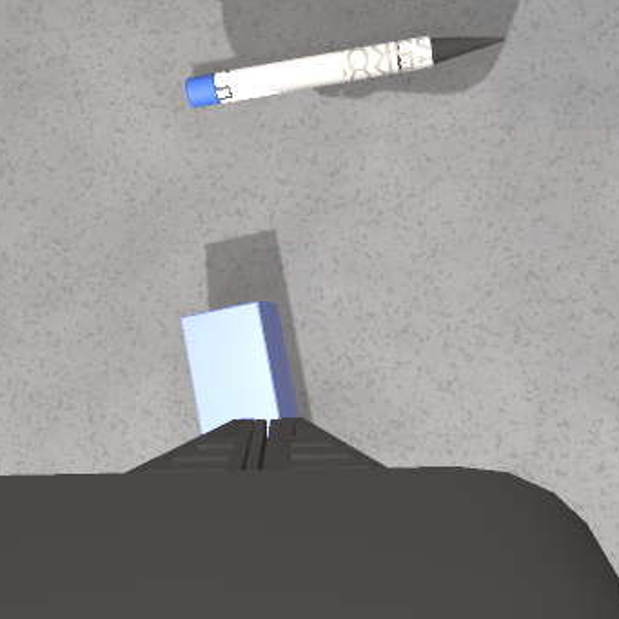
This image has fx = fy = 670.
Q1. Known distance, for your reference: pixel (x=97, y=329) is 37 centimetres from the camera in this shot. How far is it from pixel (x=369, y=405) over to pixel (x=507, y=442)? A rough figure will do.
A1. Straight line: 7 centimetres.

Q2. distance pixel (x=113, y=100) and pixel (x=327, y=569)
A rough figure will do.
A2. 34 centimetres

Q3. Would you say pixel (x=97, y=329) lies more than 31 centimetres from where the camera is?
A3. yep

